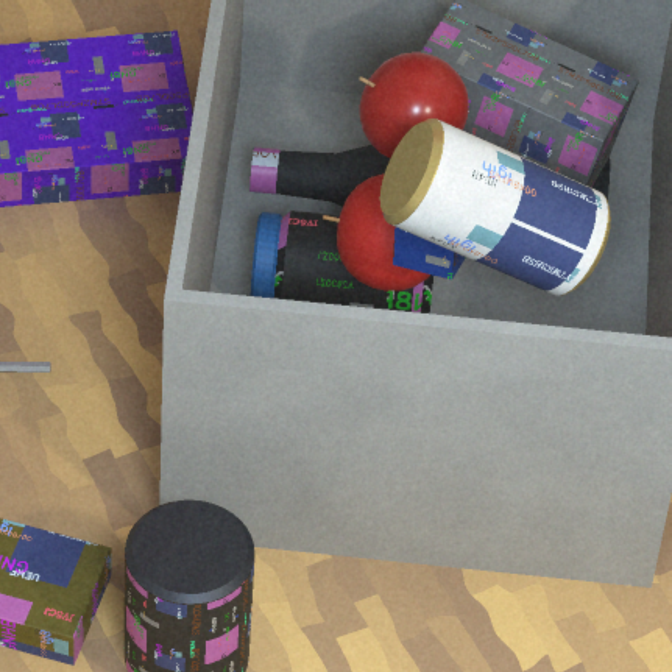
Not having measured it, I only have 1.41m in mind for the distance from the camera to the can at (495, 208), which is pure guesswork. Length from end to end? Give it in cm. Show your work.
Depth: about 194.4 cm
Edge pixels: (389, 161), (600, 254)
Apparent size = sqrt((600 - 389)^2 + (254 - 161)^2) = 231 px
Focal length: about 3350 px
Actual size = depth * apparent size / focal length = 194.4 * 231 / 3350 = 13.4 cm
